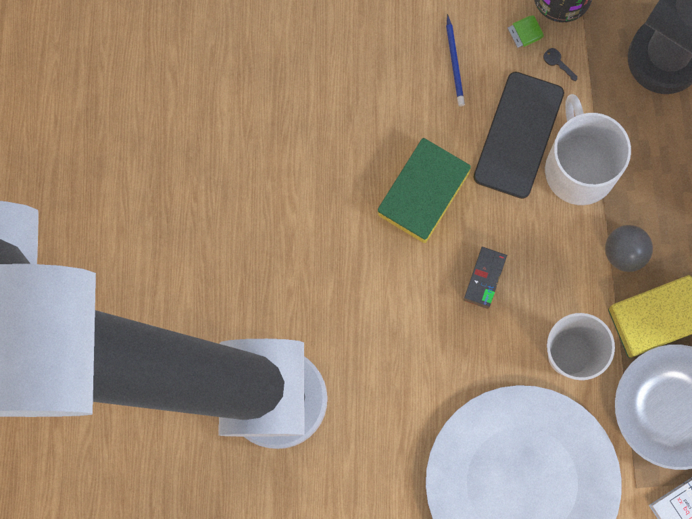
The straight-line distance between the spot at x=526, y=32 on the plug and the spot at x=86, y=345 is 927 millimeters.
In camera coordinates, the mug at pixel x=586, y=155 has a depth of 1666 millimeters.
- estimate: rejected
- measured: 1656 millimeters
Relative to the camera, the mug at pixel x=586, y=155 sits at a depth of 1656 millimeters.
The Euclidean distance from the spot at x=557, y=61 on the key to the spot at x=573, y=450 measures 482 millimeters.
